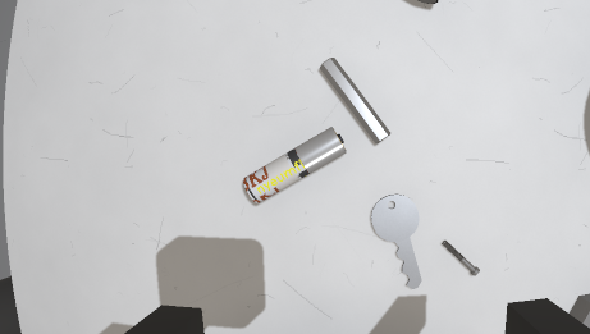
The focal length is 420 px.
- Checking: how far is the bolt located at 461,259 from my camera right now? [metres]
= 0.192
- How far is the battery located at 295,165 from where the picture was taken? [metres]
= 0.191
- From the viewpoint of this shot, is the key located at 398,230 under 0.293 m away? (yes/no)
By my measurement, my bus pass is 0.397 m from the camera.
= Yes
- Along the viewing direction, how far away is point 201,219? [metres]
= 0.214
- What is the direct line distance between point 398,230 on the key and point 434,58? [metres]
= 0.088
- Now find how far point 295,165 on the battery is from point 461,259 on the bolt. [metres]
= 0.095
